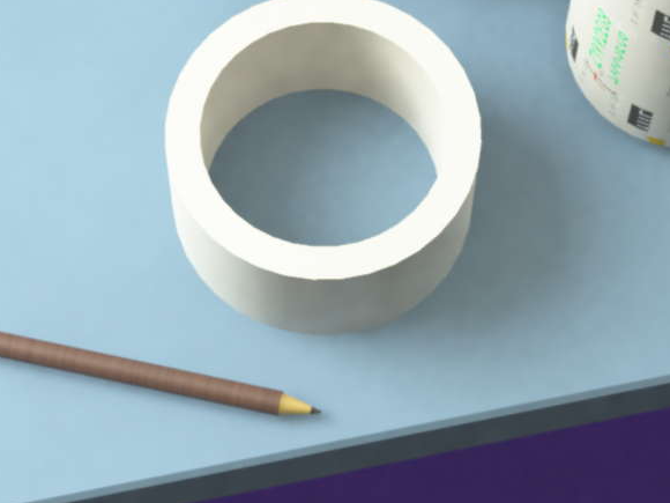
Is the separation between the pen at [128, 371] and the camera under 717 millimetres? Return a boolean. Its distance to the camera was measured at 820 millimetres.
false
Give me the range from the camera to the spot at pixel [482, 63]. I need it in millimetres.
870 millimetres
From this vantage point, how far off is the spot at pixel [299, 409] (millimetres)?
818 millimetres
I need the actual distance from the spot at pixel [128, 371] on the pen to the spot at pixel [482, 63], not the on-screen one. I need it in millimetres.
158 millimetres
